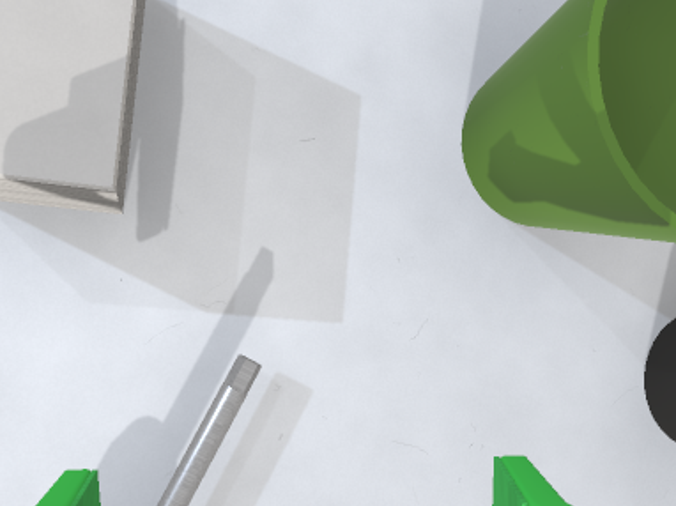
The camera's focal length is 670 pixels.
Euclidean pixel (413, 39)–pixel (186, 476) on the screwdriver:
16.6 centimetres
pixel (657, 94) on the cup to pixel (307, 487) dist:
18 centimetres
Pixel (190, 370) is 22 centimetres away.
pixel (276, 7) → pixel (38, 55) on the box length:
10 centimetres
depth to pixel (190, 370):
22 centimetres
